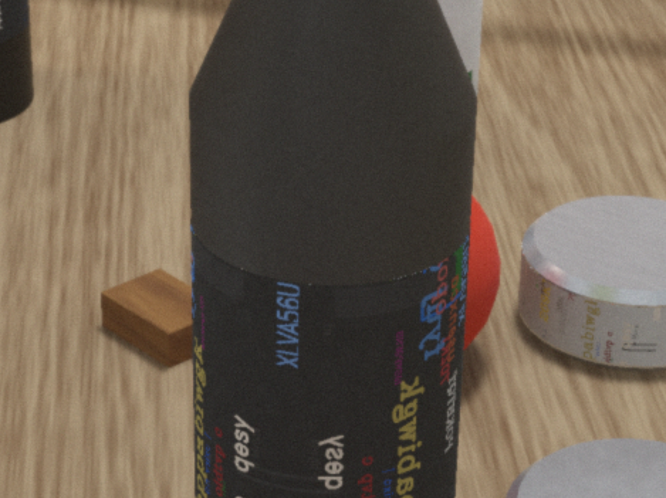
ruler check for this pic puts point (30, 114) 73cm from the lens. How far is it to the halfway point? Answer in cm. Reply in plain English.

That would be 36.5cm.

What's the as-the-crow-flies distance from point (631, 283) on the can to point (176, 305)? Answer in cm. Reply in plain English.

Straight line: 12.9cm.

